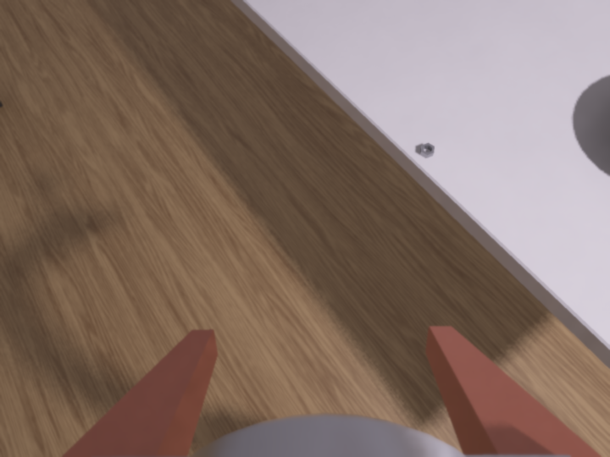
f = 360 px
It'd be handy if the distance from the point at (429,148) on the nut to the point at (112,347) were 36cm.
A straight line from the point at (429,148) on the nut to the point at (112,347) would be 120.6cm long.
